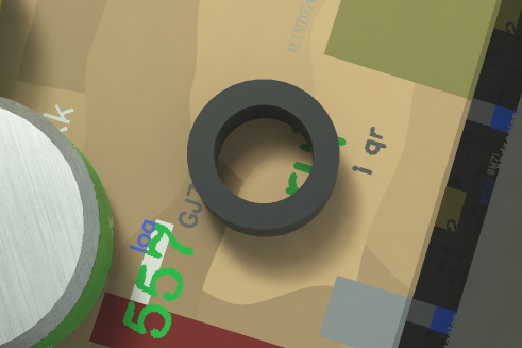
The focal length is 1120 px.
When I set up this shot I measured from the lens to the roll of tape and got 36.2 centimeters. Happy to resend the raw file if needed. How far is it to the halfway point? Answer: 18.1 centimeters.
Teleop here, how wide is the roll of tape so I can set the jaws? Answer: 4.9 centimeters.
